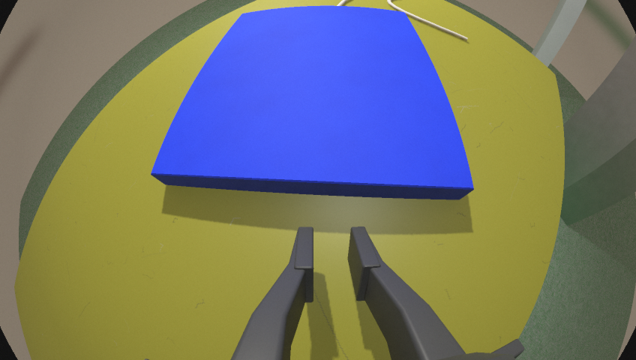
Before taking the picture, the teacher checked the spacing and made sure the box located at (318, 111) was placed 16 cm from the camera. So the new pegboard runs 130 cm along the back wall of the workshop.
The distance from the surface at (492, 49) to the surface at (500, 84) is 11.9 cm.
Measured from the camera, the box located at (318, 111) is 16 cm away.
